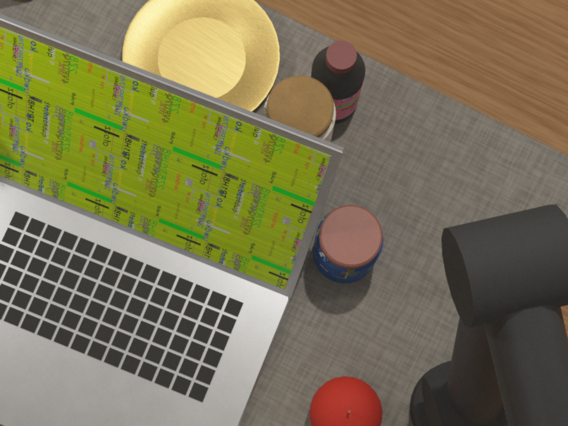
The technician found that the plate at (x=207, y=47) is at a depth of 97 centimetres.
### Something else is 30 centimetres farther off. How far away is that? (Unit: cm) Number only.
127

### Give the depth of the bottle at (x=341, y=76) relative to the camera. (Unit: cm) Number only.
86.6

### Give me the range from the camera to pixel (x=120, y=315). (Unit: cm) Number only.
90.8

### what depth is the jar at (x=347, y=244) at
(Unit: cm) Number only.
85.4

